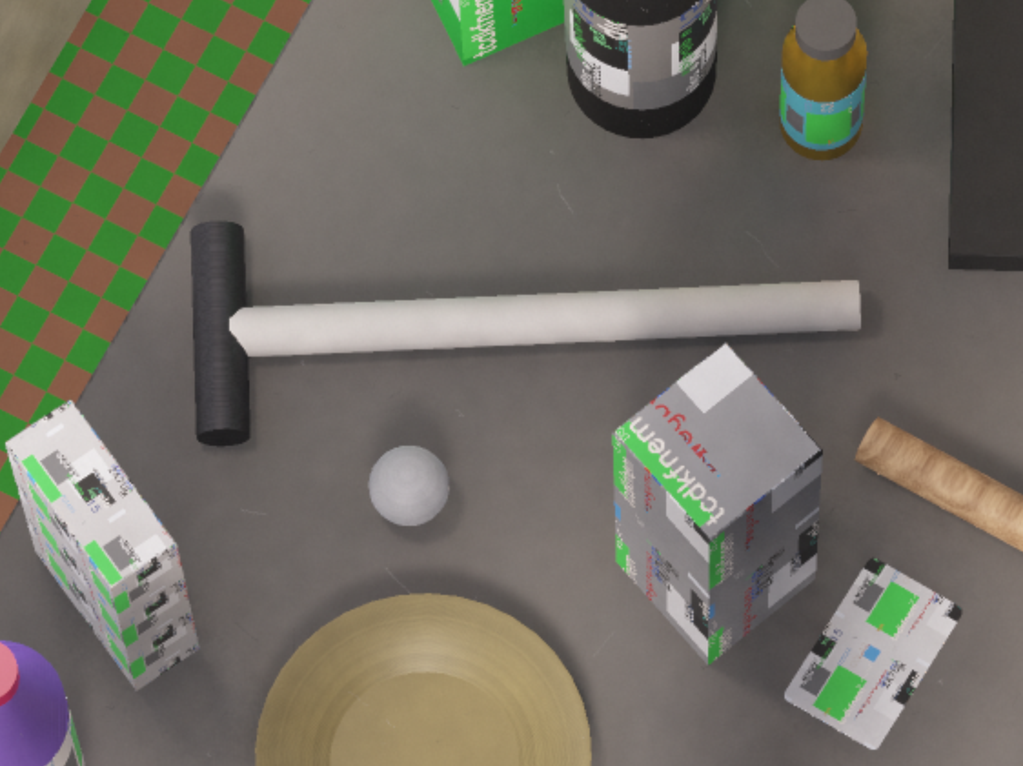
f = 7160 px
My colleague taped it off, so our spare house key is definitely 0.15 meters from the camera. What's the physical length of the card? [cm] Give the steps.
Distance from the camera ≈ 353.5 cm
Edge pixels: (828, 724), (918, 582)
Size in pixels = √((918 - 828)² + (724 - 582)²) = 168 px
Actual size = distance from the camera · size in pixels / focal length = 353.5 · 168 / 7160 = 8.3 cm
